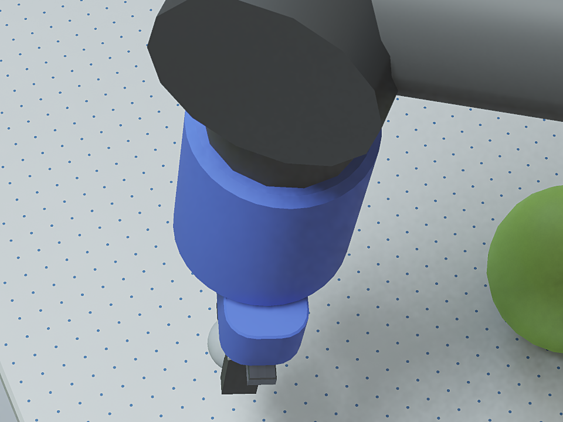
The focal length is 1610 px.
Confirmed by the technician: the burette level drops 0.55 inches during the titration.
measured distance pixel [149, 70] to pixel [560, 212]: 9.9 inches
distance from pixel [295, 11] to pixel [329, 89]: 1.1 inches
